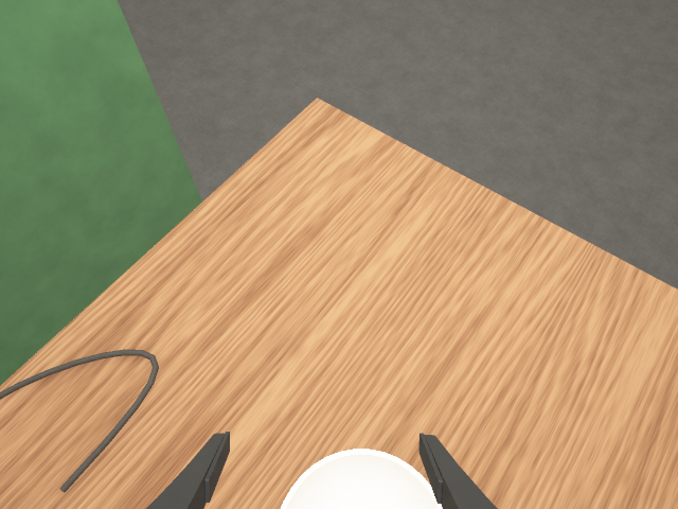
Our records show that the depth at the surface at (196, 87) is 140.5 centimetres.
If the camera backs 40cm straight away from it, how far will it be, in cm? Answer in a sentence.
That would be 180.5cm.
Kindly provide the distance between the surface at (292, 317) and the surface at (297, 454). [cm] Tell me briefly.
9.1cm
